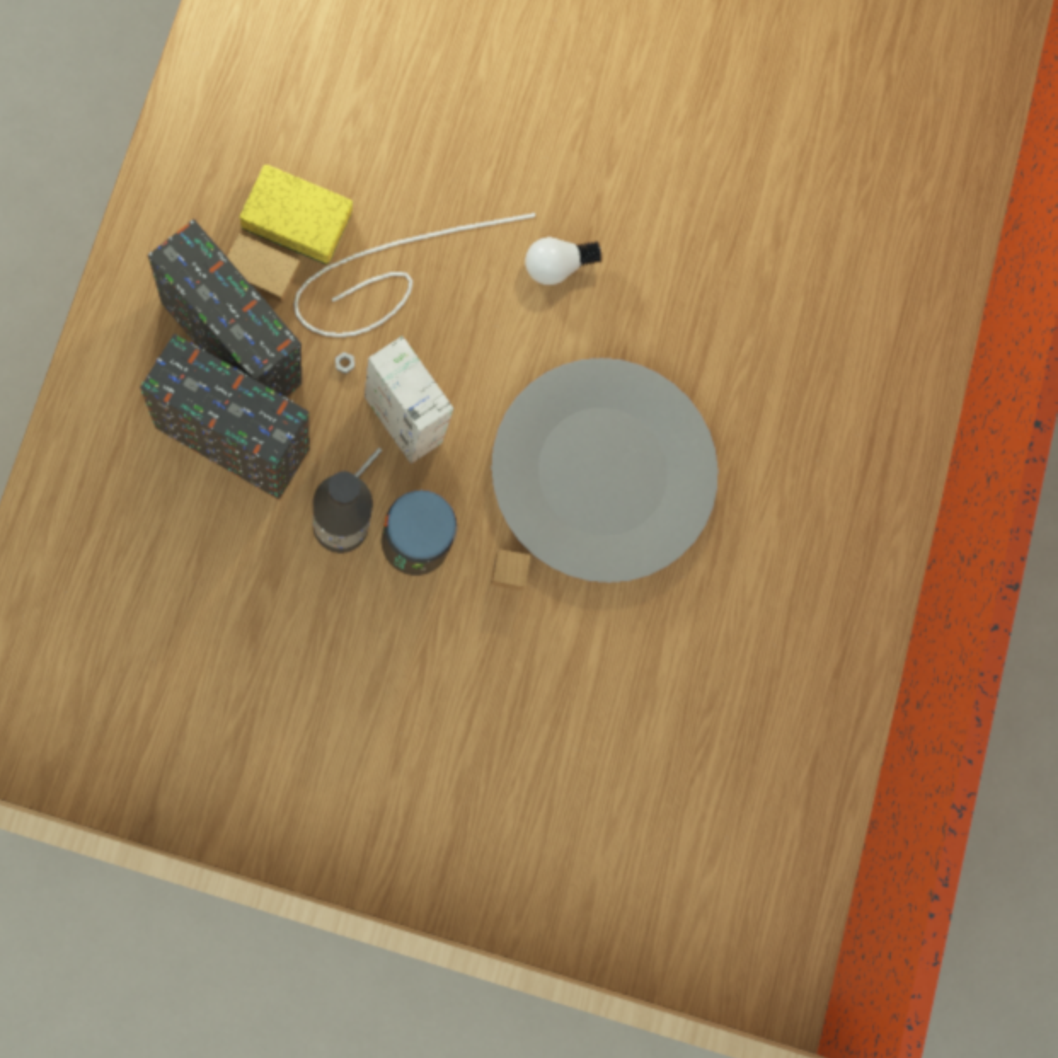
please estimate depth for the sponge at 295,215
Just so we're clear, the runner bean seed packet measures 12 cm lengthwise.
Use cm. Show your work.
True size ≈ 10.8 cm
Endpoints: (250, 195), (341, 233)
Apparent size = sqrt((341 - 250)^2 + (233 - 195)^2) = 99 px
Focal length ≈ 1910 px
Distance = focal length * true size / apparent size = 1910 * 10.8 / 99 = 208.4 cm
